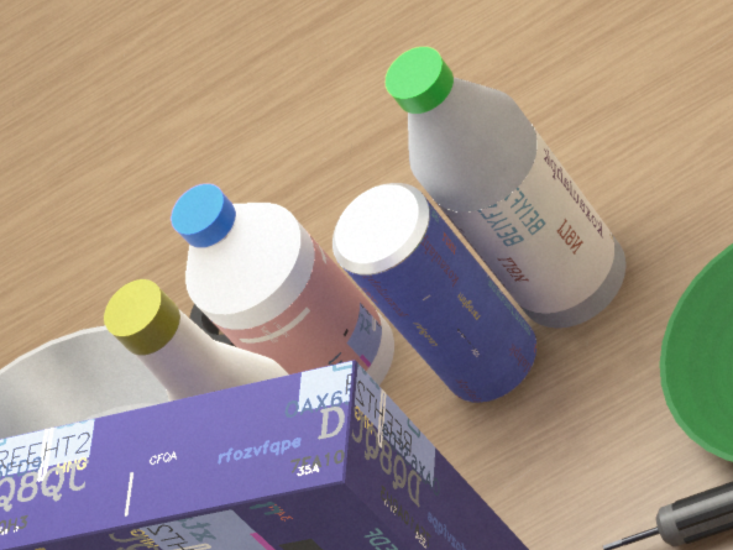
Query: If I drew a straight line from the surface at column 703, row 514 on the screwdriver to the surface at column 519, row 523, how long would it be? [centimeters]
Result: Roughly 11.1 centimeters.
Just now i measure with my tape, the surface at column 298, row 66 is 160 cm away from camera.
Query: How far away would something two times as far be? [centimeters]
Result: Going by the figure you gave, it's 320 centimeters.
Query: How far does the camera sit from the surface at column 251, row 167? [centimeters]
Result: 157.2 centimeters.
